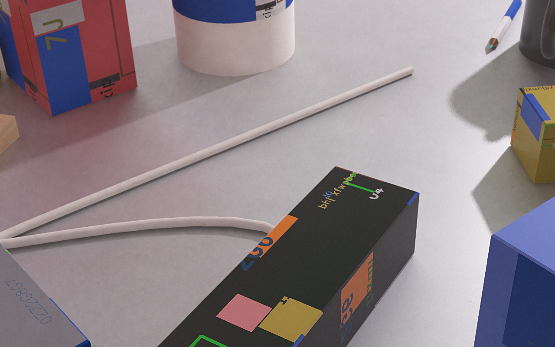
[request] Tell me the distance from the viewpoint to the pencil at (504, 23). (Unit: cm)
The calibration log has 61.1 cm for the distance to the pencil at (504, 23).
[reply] 61.1 cm
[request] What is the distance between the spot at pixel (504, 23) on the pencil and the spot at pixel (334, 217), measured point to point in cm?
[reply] 31.3 cm
